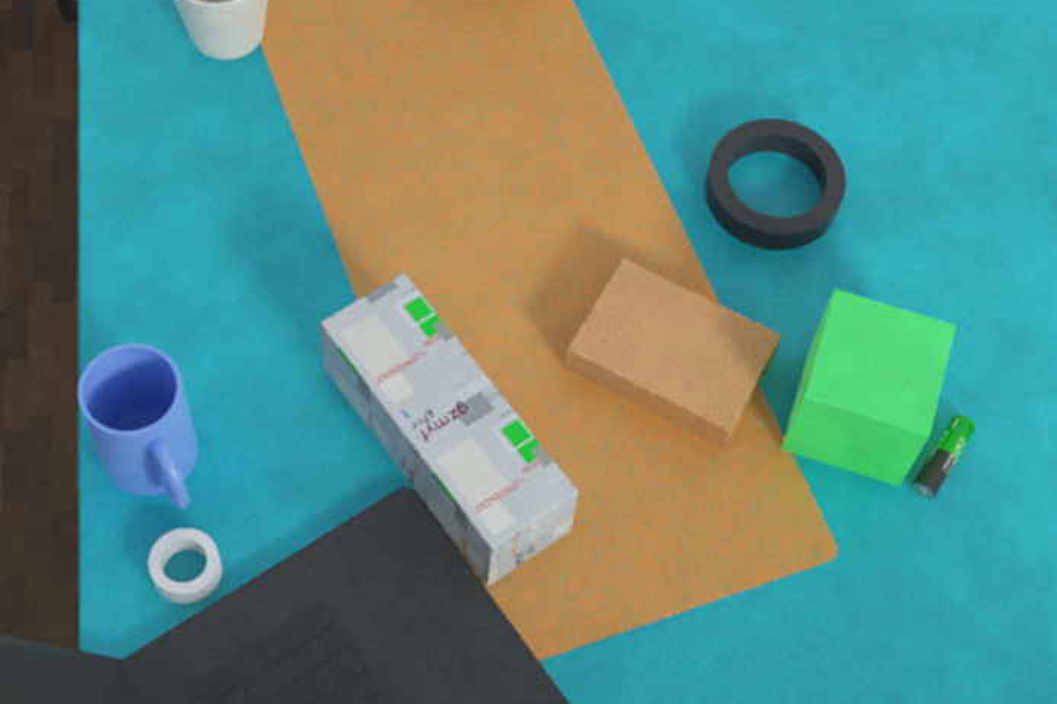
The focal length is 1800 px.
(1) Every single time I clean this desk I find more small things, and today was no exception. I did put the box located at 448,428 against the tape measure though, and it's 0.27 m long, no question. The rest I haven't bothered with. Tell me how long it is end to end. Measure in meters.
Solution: 0.27
